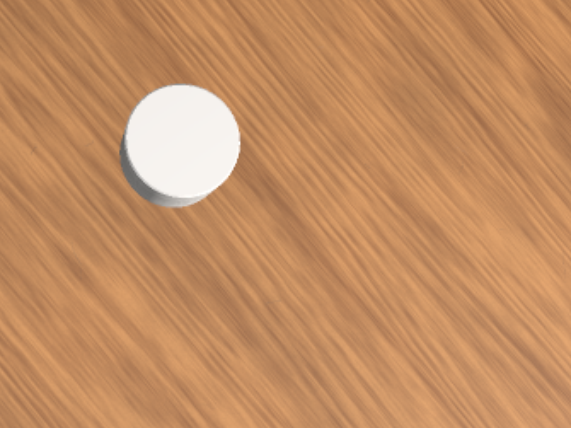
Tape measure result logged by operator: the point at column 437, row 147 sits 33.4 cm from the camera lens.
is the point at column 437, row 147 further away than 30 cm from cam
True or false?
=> True
